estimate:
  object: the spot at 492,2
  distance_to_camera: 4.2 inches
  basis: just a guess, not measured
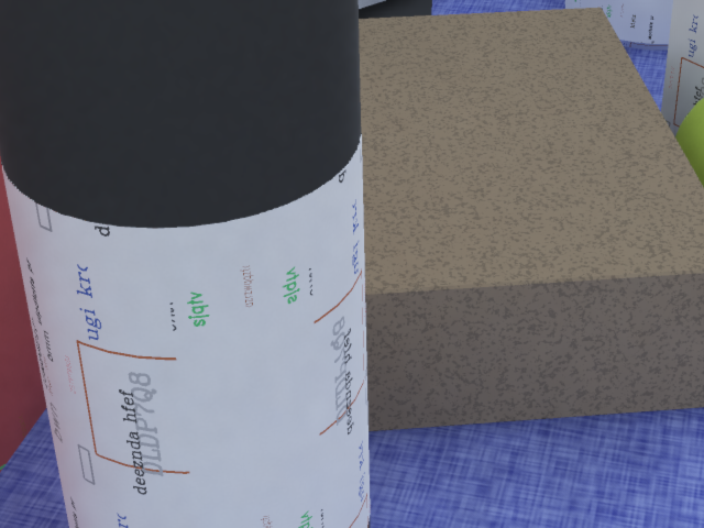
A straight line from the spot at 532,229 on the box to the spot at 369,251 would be 2.1 inches long.
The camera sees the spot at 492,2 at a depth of 28.7 inches.
